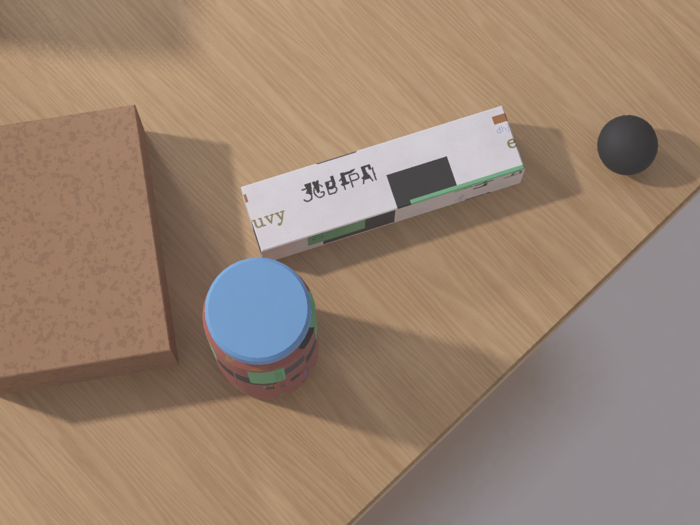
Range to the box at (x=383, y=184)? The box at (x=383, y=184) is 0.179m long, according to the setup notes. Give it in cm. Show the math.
Real size = 17.9 cm, as given
Edges: (252, 225), (515, 143)
Size in pixels = √((515 − 252)² + (225 − 143)²) = 275 px
Focal length ≈ 1930 px
Depth = focal length × real size / size in pixels = 1930 × 17.9 / 275 = 125.6 cm
